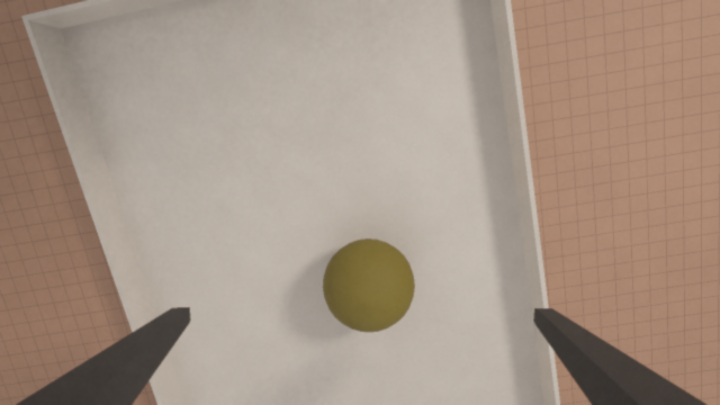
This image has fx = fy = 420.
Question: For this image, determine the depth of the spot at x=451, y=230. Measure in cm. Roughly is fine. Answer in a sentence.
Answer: The spot at x=451, y=230 has a depth from the camera of 21 centimeters.

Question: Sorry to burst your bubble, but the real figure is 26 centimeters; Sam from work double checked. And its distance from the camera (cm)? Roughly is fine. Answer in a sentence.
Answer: In camera coordinates, the spot at x=451, y=230 has a depth of 26 centimeters.

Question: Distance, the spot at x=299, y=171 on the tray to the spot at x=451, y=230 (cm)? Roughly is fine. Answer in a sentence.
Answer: The 3D distance between the spot at x=299, y=171 on the tray and the spot at x=451, y=230 comes to 10 centimeters.

